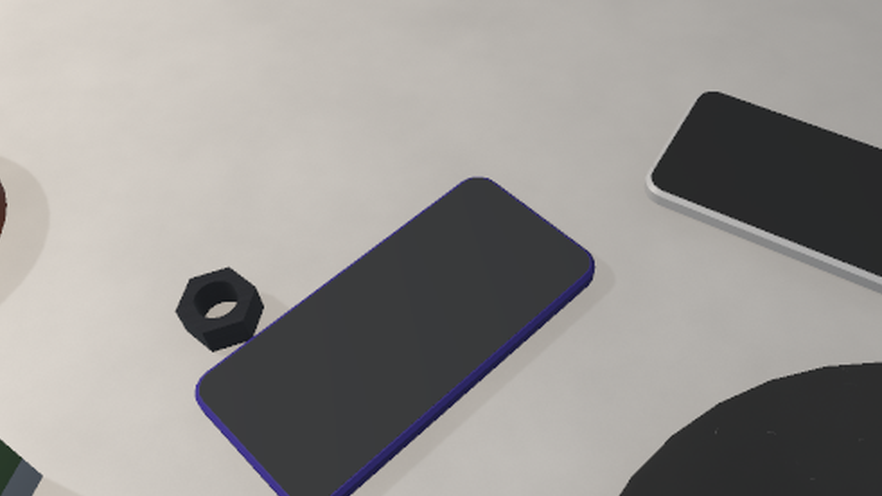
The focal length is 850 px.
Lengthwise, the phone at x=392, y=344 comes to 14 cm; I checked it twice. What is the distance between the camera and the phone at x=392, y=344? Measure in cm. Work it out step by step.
Actual size ≈ 14.0 cm (given)
Opposite edges: (246, 461), (531, 211)
Apparent size = √((531 - 246)² + (461 - 211)²) = 379 px
Depth = focal length × actual size / apparent size = 850 × 14.0 / 379 = 31.4 cm
